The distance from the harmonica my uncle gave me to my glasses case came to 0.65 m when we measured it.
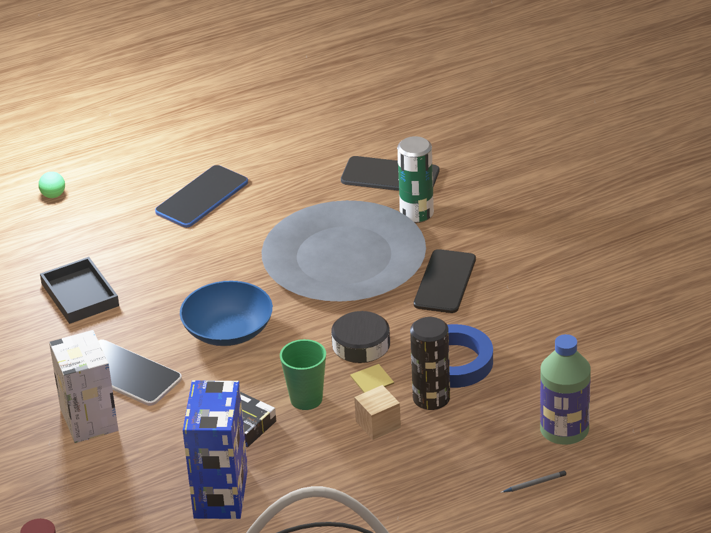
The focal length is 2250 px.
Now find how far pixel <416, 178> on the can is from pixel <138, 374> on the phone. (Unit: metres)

about 0.54 m

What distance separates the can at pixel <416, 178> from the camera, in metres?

about 3.46 m

